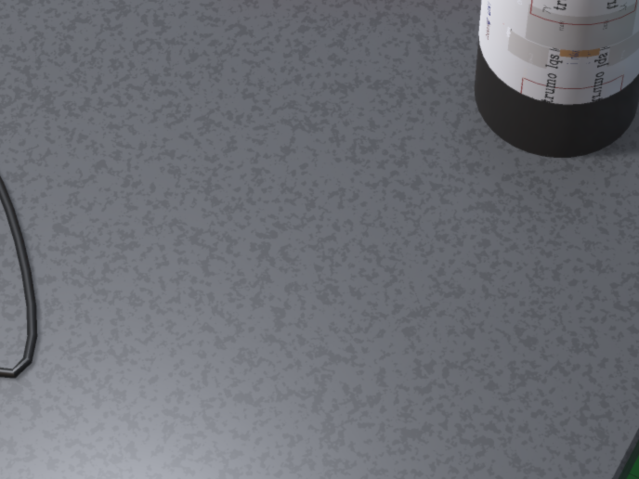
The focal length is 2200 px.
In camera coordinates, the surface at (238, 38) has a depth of 40.8 inches.
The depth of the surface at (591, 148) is 39.2 inches.
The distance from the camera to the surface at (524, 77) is 37.7 inches.
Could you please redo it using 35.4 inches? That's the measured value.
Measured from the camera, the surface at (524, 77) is 35.4 inches away.
